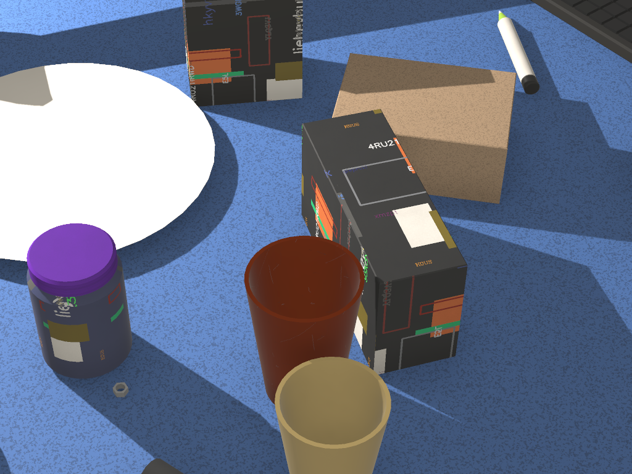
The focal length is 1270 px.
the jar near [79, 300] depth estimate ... 86.6 cm
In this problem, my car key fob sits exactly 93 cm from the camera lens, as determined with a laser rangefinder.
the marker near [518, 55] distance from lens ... 119.4 cm
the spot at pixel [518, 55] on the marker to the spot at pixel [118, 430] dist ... 54.1 cm
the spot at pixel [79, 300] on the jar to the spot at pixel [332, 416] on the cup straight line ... 18.9 cm
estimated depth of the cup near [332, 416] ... 85.7 cm
